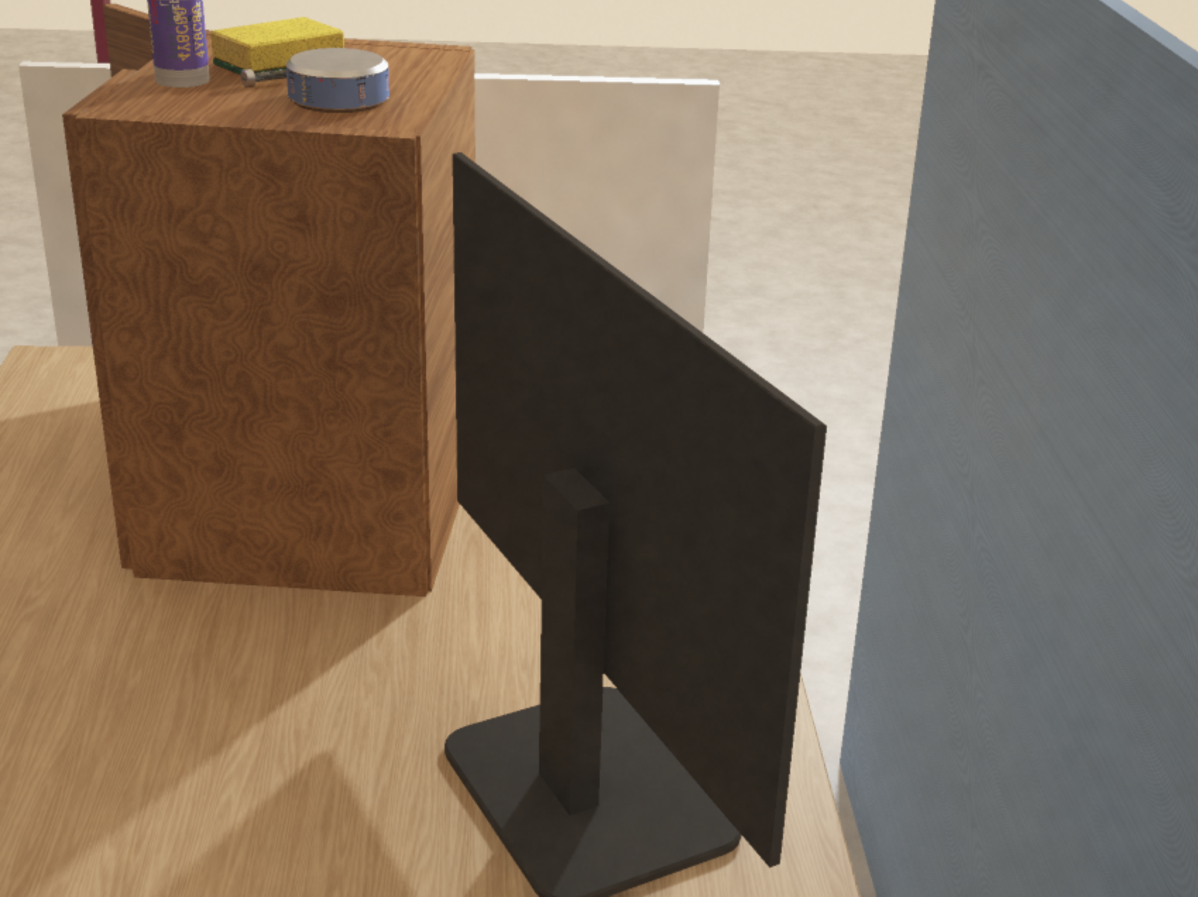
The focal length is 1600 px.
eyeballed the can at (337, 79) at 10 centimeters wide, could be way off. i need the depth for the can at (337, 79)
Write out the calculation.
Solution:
Physical size ≈ 8.3 cm
Endpoints: (287, 80), (388, 80)
Size in the image = 388 - 287 = 101 px
Distance = focal length * physical size / size in the image = 1600 * 8.3 / 101 = 131.5 cm
